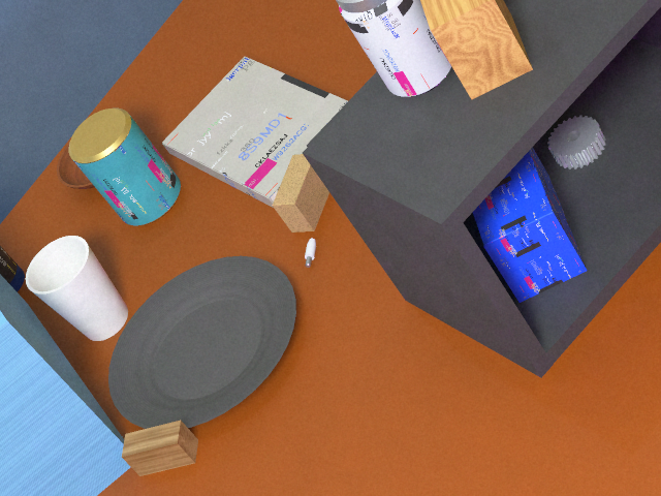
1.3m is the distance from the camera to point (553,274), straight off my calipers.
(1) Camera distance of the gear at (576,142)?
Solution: 1.37m
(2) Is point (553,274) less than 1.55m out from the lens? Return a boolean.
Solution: true
